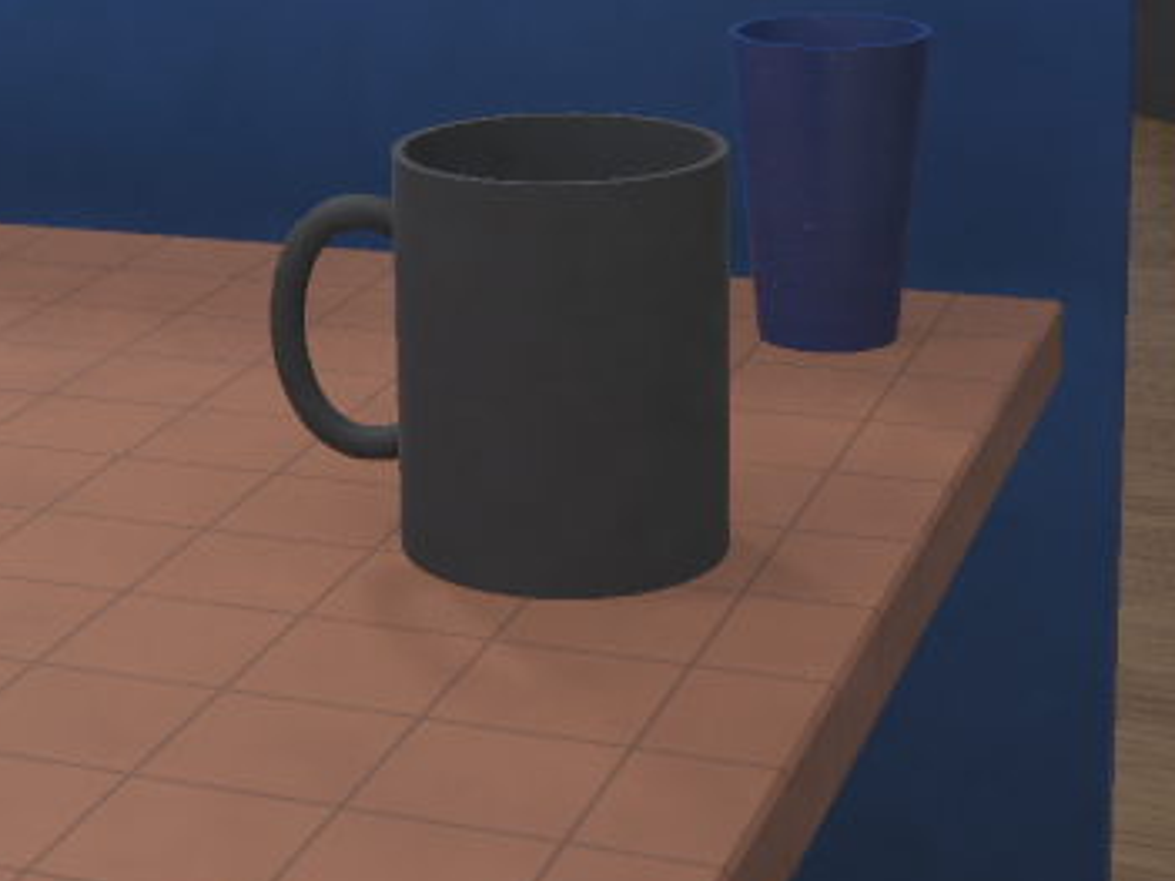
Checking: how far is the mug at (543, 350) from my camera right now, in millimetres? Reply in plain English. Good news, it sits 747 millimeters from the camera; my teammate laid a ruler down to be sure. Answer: The answer is 747 millimeters.
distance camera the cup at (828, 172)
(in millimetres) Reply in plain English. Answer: Depth: 952 millimeters.
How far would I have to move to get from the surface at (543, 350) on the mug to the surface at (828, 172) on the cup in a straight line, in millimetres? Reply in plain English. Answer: Straight line: 240 millimeters.
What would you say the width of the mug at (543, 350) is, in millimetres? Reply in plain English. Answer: 126 millimeters wide.
